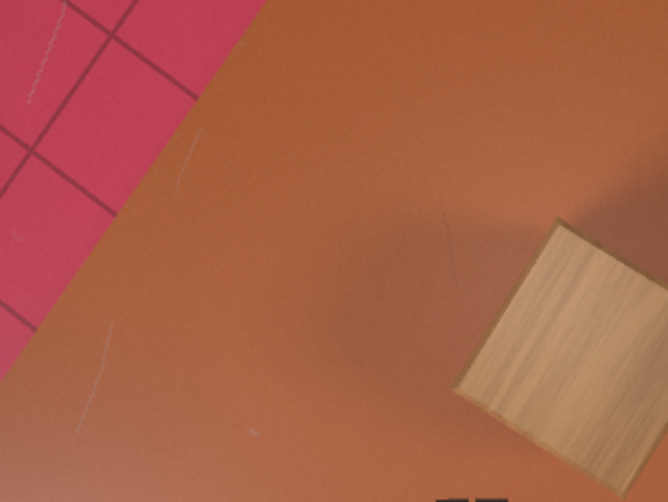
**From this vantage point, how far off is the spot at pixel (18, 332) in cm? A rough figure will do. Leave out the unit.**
20

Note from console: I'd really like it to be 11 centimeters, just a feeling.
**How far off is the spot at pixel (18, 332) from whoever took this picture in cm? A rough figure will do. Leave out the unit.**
20

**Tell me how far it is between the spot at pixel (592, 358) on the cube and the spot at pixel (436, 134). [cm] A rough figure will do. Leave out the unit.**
7

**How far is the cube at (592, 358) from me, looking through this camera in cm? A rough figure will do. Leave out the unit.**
13

